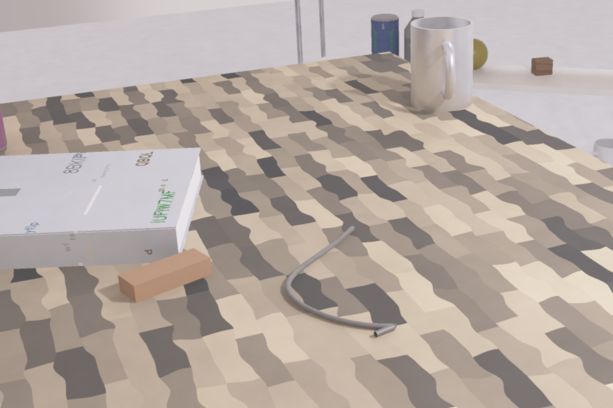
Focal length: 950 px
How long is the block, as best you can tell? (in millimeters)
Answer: Approximately 65 millimeters
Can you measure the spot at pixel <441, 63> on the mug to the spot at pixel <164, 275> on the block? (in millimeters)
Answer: Approximately 443 millimeters
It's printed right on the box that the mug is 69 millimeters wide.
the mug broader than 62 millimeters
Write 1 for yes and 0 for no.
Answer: 1
